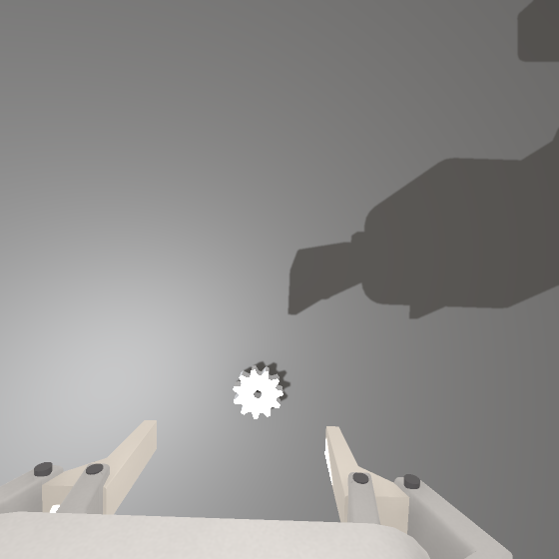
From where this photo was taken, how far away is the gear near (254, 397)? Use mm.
232 millimeters.

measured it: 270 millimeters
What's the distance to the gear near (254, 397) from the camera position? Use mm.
270 millimeters.

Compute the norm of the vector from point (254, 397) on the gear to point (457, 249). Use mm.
203 millimeters.

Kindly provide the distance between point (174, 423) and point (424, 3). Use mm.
391 millimeters.

